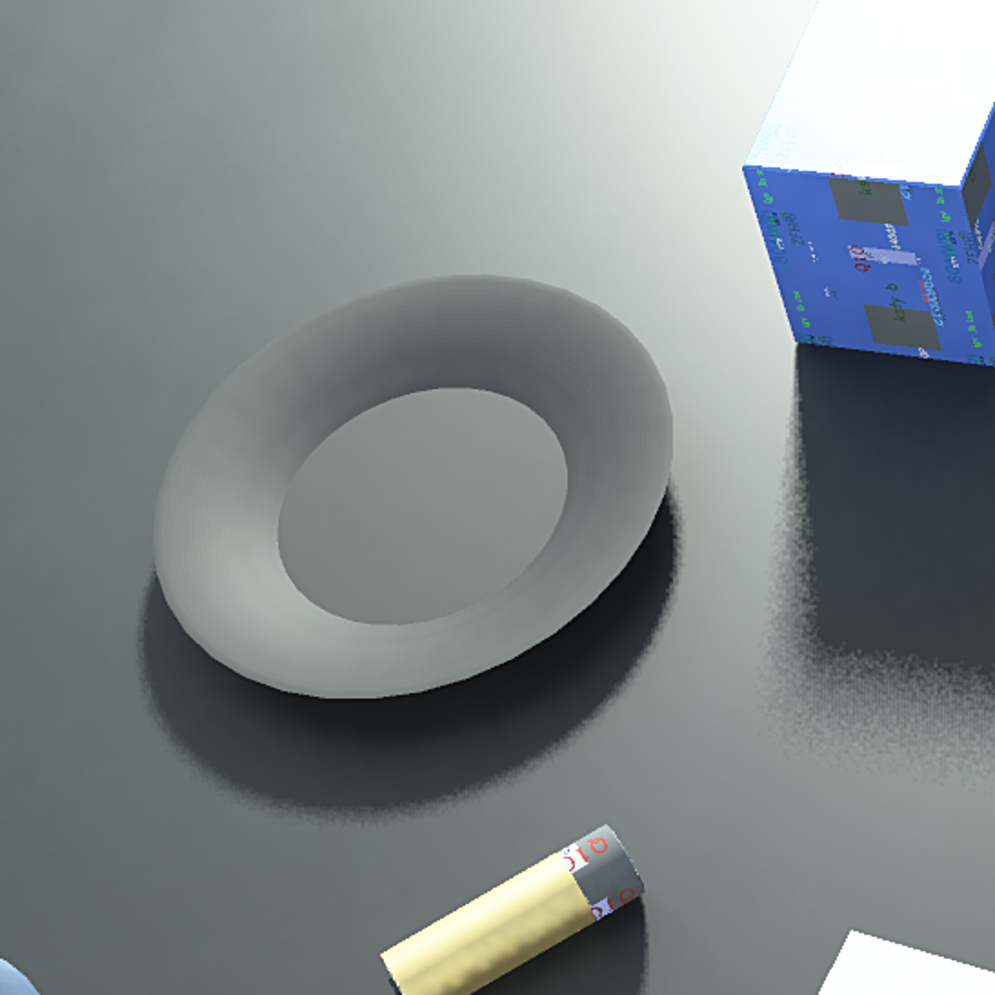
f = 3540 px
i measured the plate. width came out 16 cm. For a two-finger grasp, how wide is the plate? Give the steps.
Physical size ≈ 16.0 cm, as given
No estimate is needed, so the answer is 16.0 cm.
